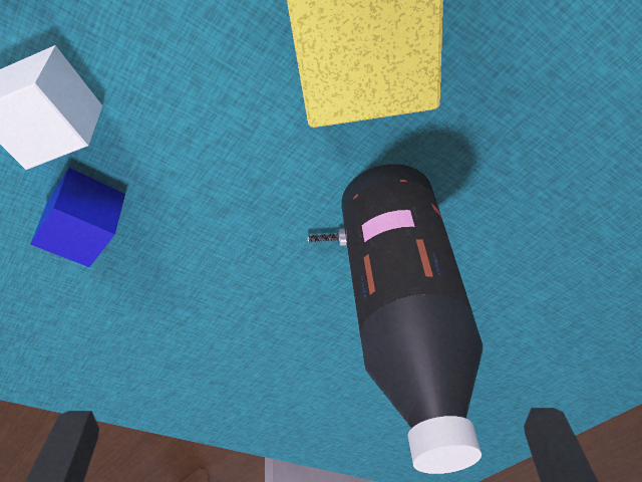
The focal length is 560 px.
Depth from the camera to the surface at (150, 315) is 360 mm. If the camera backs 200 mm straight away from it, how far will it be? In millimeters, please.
560 mm
